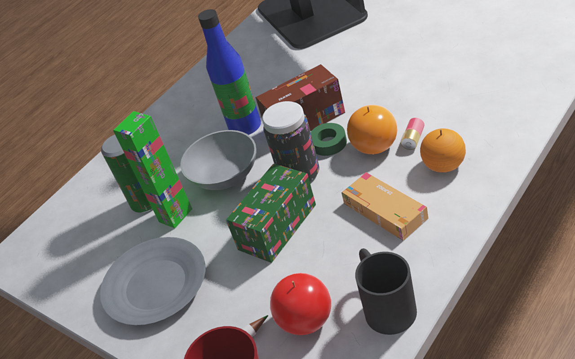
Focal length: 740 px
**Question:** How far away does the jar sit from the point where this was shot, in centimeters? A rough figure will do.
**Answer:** 110 cm

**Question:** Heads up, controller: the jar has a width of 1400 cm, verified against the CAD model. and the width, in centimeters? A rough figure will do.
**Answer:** 1400 cm can't be right. It looks like about 7 cm.

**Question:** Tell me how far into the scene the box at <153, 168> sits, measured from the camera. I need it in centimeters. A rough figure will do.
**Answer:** 109 cm

